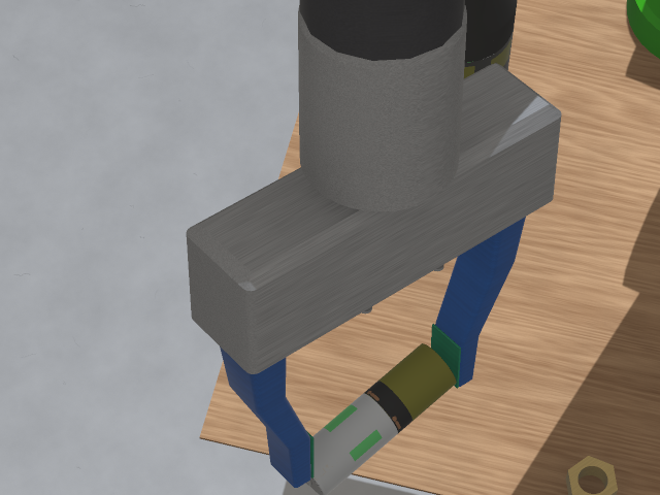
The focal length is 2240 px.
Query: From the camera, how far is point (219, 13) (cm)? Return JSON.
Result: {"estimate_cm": 252.7}
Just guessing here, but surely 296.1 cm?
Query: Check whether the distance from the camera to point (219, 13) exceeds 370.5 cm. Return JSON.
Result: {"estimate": false}
